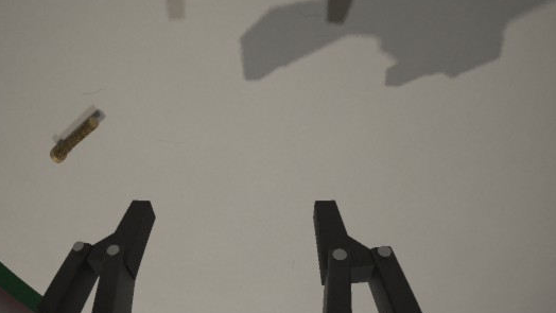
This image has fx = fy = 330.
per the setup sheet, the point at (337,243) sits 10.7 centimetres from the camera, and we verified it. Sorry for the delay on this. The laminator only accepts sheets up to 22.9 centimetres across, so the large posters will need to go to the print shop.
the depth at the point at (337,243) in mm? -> 107 mm.
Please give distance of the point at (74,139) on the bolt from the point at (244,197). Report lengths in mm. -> 124 mm.
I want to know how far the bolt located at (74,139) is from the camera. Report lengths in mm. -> 185 mm.
